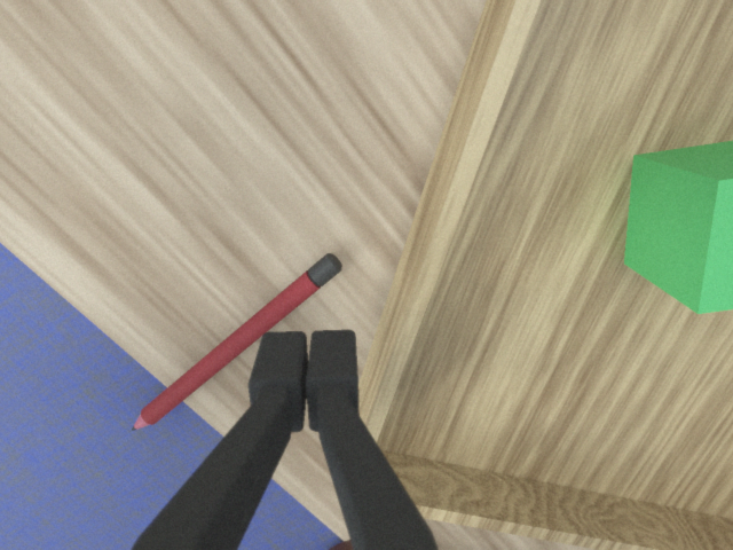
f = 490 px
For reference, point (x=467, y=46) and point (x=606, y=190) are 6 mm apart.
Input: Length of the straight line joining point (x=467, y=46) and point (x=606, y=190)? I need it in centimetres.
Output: It looks closer to 6 cm, so I'd double-check that 6 mm.
